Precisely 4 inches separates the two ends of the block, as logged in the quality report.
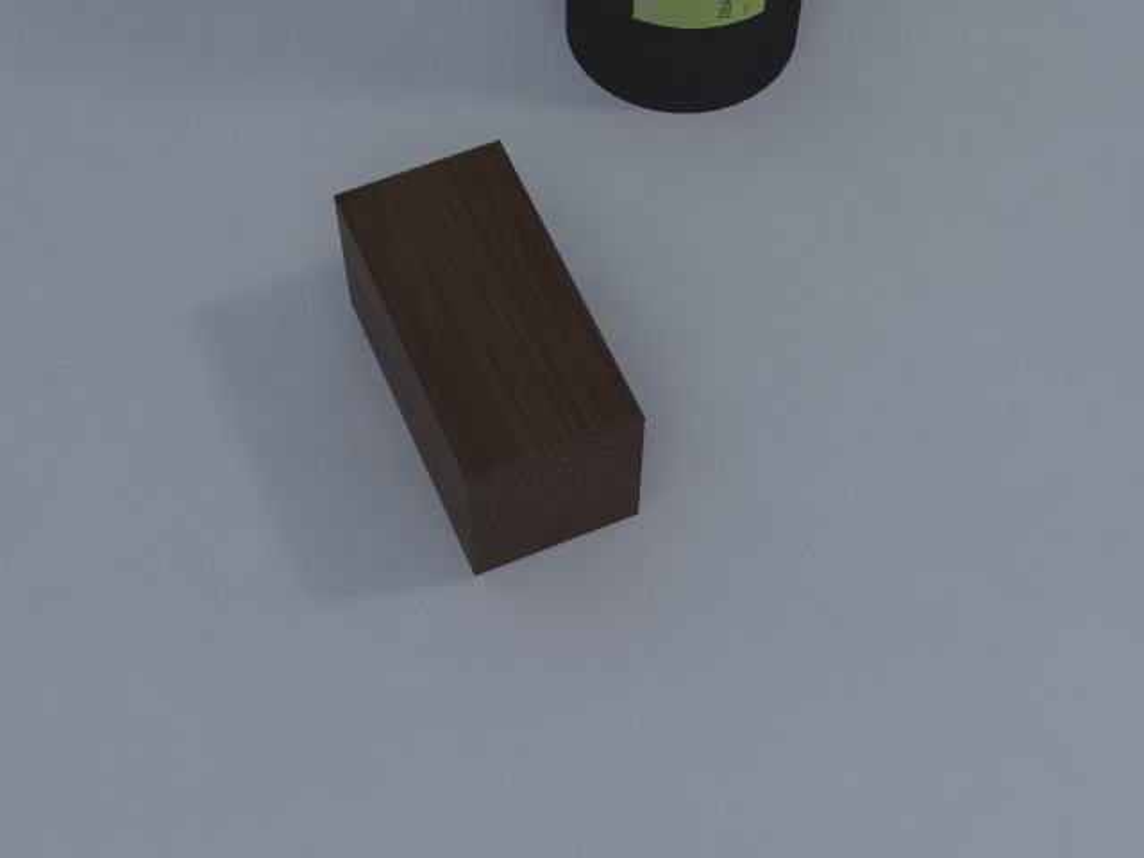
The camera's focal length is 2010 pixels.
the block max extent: 4 inches
